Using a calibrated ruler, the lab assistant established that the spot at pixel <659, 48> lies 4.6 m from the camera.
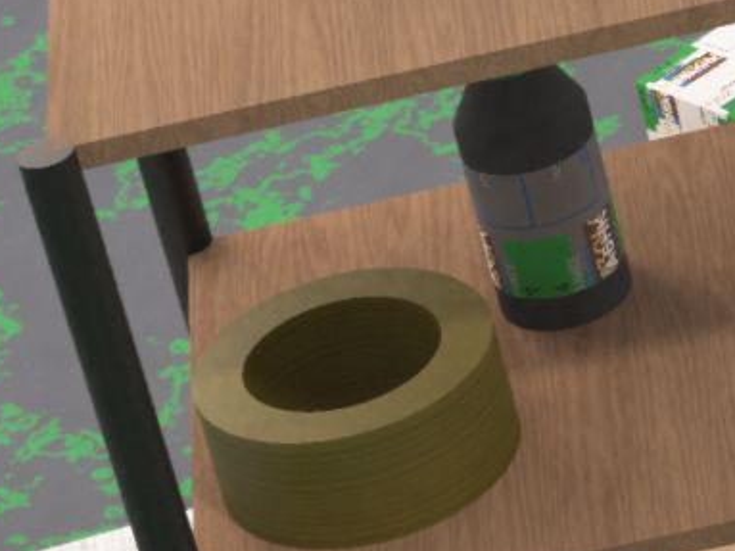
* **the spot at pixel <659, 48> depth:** 4.6 m
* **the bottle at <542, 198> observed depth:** 2.12 m
